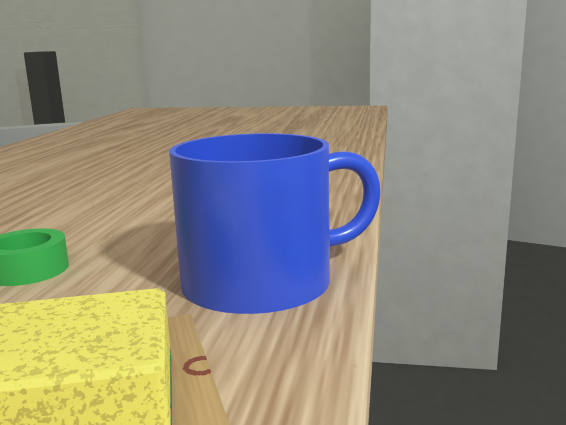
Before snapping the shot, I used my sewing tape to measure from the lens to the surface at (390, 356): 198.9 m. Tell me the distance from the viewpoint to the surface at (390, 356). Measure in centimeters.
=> About 198.9 centimetres, going by the photo. Is 198.9 m a typo?
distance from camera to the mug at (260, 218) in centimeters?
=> 28.4 centimetres
